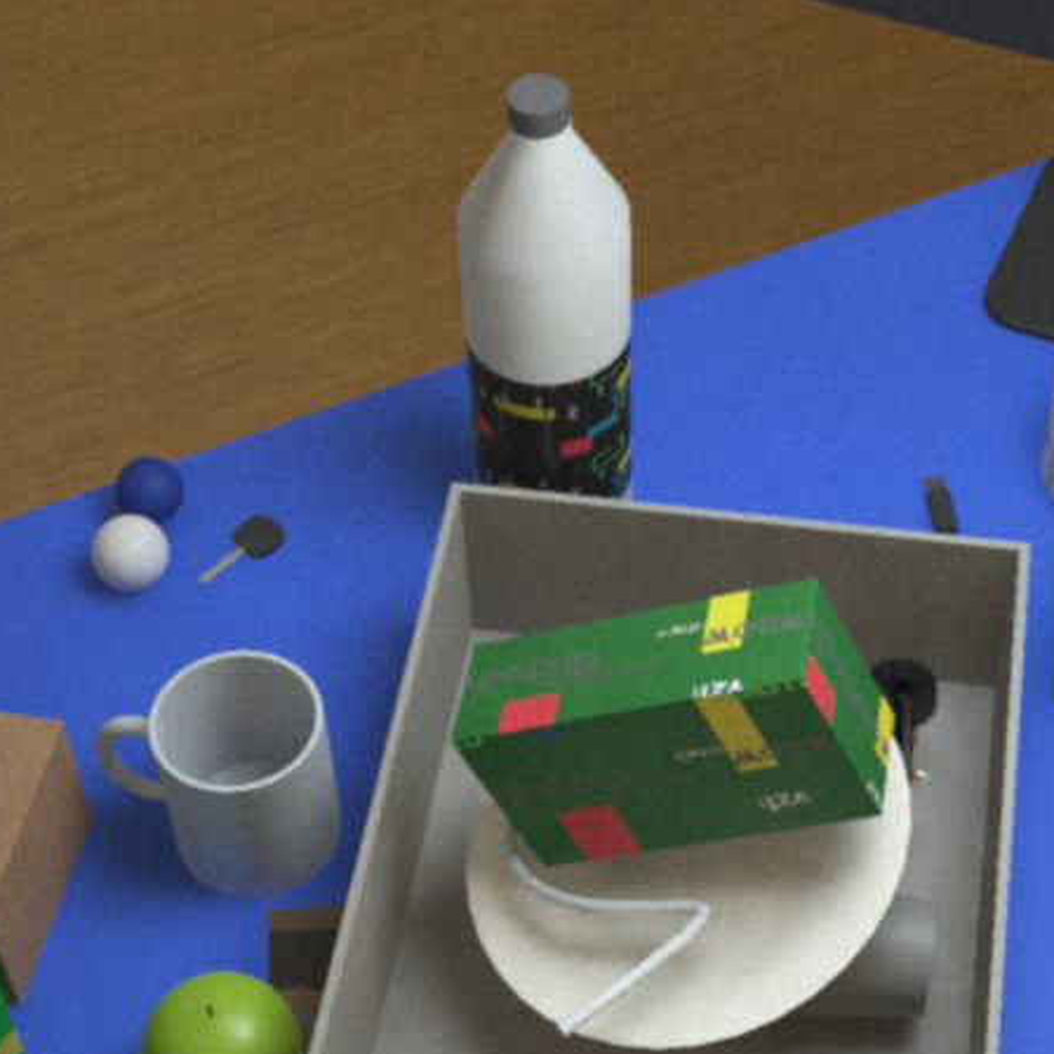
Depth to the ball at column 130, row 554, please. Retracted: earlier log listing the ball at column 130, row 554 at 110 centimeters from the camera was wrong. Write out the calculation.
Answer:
Actual size ≈ 4.1 cm
Endpoints: (92, 552), (168, 552)
Size in pixels = 168 − 92 = 76 px
Focal length ≈ 2520 px
Depth = focal length × actual size / size in pixels = 2520 × 4.1 / 76 = 135.9 cm
